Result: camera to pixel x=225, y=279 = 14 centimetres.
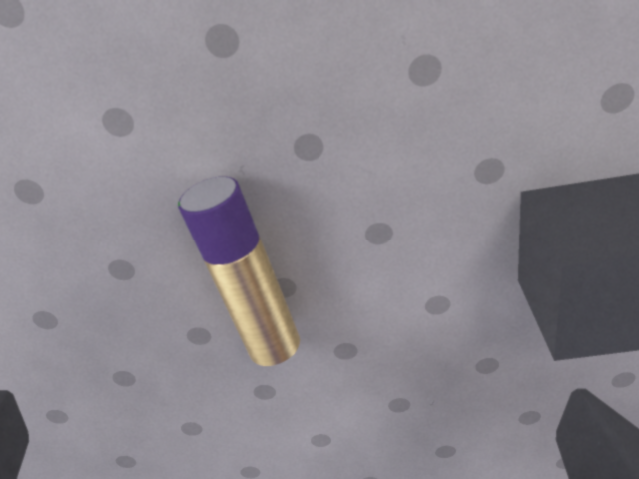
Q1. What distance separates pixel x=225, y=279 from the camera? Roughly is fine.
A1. 14 centimetres

